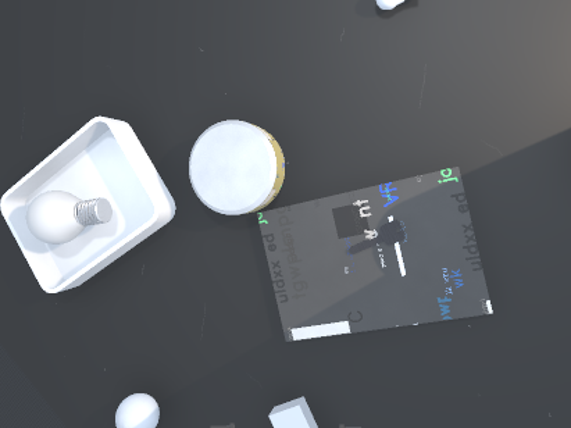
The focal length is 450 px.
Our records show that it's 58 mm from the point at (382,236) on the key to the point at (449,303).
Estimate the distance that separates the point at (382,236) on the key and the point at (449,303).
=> 58 mm
